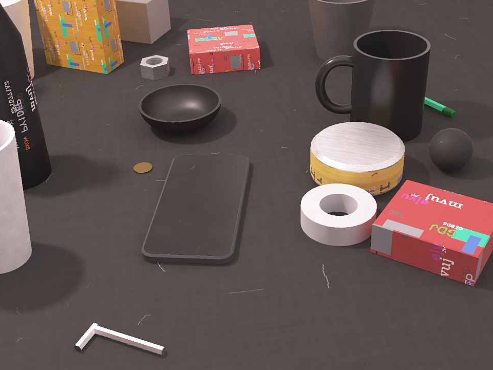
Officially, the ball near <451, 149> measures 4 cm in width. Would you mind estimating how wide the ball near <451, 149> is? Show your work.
Actual size ≈ 4.0 cm (given)
There's nothing to calculate: the width is 4.0 cm.
